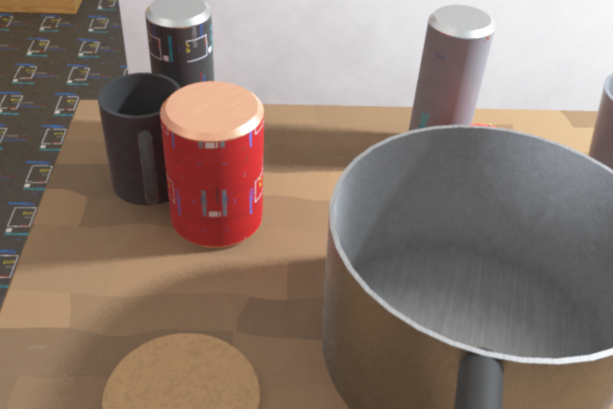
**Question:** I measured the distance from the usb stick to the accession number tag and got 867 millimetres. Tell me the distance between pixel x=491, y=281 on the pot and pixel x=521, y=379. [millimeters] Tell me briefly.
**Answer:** approx 188 millimetres

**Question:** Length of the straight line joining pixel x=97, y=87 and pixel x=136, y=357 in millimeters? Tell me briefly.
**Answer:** Somewhere around 1792 millimetres.

